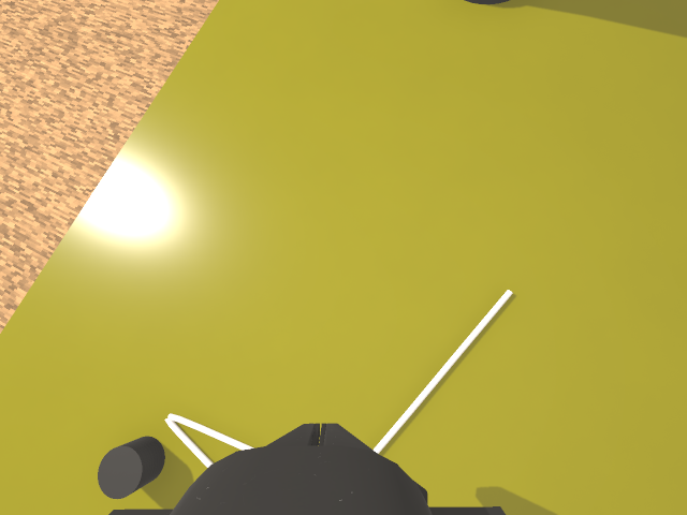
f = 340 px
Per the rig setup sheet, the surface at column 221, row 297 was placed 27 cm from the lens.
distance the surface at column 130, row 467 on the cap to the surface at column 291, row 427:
10.6 cm.
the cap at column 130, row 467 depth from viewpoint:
22.3 cm.
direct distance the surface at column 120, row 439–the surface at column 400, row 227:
26.4 cm.
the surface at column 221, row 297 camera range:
27 cm.
